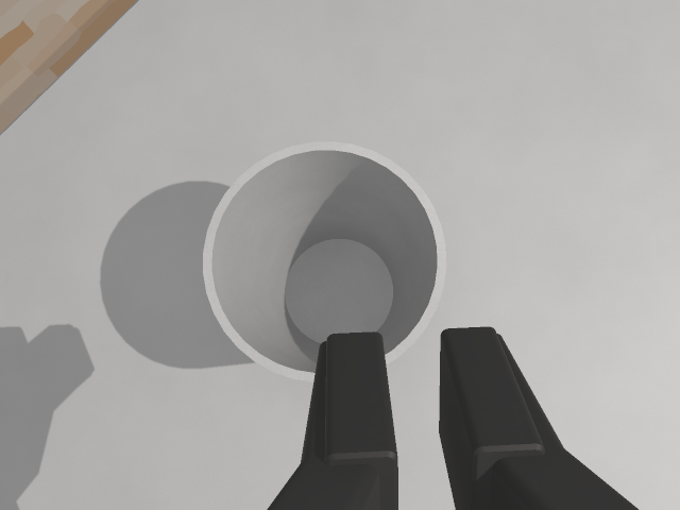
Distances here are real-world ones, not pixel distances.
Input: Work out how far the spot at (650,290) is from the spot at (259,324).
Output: roughly 184 mm
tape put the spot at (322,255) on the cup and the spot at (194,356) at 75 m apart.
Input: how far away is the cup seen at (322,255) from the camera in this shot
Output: roughly 341 mm
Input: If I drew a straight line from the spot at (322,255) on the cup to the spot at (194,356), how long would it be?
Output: I think there's been a mix-up: it looks like 75 mm, not 75 m.
